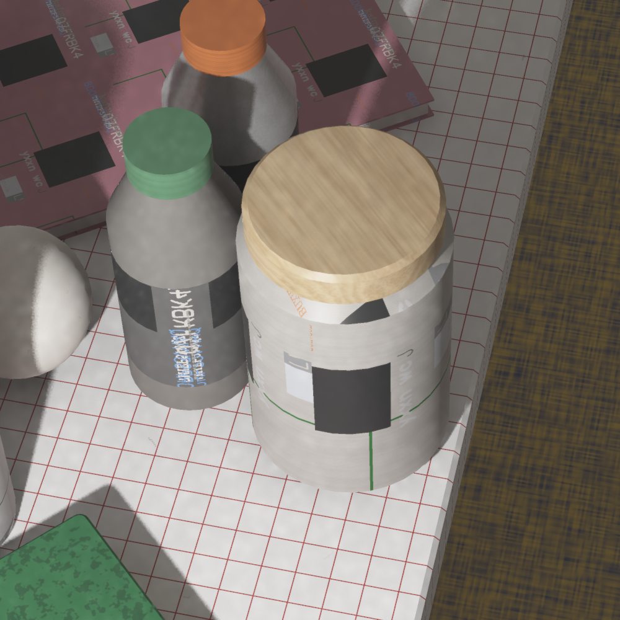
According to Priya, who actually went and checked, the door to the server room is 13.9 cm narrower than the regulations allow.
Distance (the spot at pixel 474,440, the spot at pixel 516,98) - 76.6 cm.
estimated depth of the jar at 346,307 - 76.8 cm.
